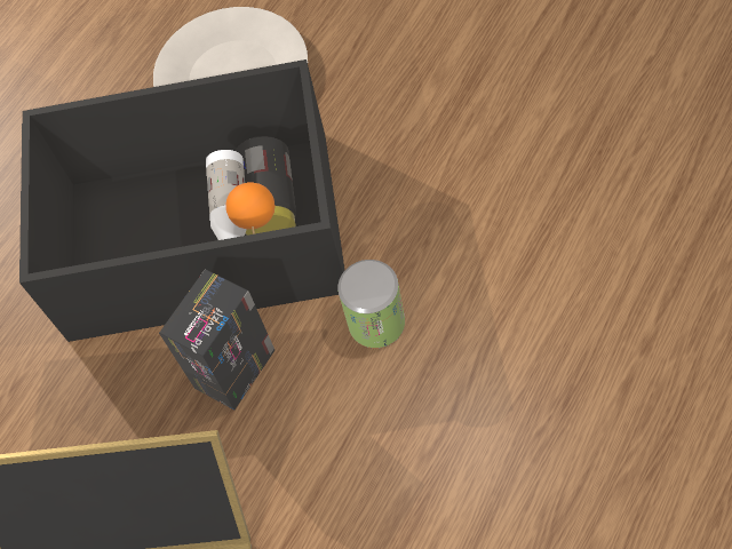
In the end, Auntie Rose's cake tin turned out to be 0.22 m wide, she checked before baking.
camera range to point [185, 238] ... 1.54 m
